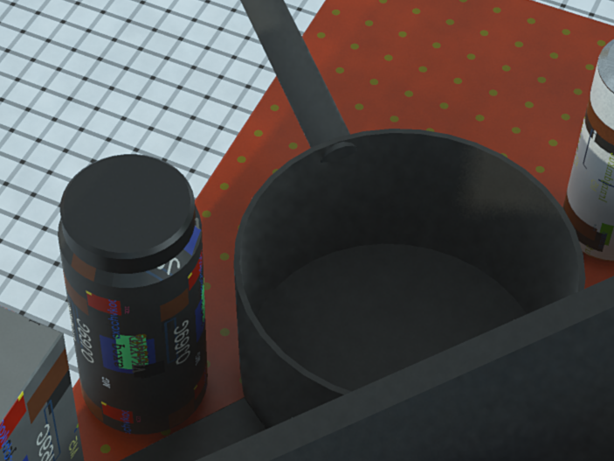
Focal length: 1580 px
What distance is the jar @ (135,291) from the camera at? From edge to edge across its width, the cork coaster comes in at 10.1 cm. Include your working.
Real size ≈ 6.5 cm
Edges: (67, 298), (203, 290)
Size in pixels = √((203 − 67)² + (298 − 290)²) = 136 px
Depth = focal length × real size ÷ size in pixels = 1580 × 6.5 ÷ 136 = 75.5 cm
